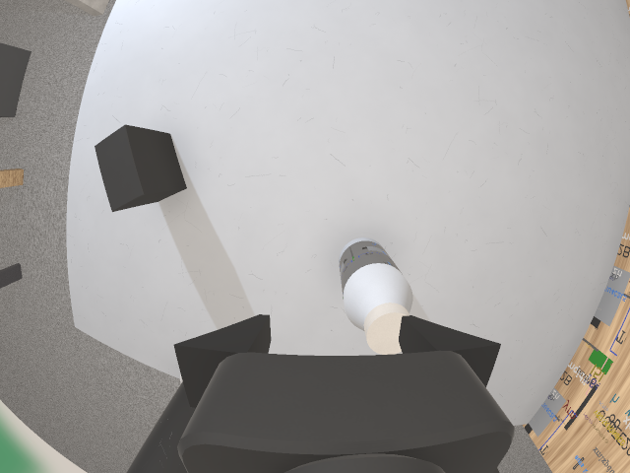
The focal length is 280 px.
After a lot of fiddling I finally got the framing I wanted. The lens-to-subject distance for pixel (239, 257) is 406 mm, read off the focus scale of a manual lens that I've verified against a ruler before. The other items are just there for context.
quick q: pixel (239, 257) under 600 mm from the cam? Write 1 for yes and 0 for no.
1
